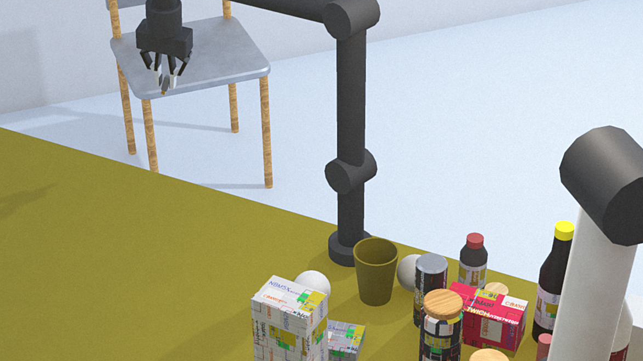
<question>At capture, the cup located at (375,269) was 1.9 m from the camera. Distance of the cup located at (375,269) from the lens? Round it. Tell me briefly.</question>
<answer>Depth: 1.9 m.</answer>
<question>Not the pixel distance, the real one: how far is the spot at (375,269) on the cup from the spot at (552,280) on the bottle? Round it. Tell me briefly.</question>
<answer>Straight line: 0.3 m.</answer>
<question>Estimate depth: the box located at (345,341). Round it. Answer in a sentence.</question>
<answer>The depth is 1.9 m.</answer>
